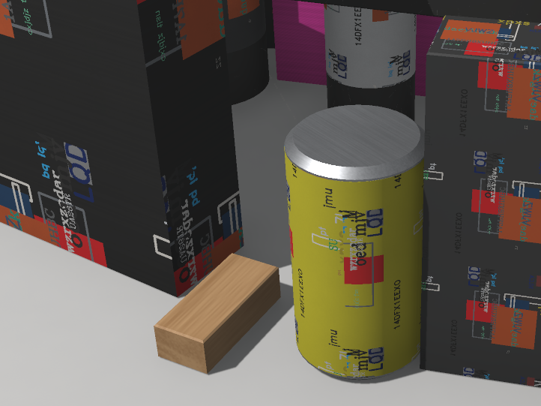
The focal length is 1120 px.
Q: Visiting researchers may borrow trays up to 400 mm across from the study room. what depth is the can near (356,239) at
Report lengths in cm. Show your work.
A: True span ~ 6.2 cm
Edge pixels: (290, 242), (422, 242)
Span in pixels = 422 - 290 = 132 px
Distance = focal length * true span / span in pixels = 1120 * 6.2 / 132 = 52.6 cm
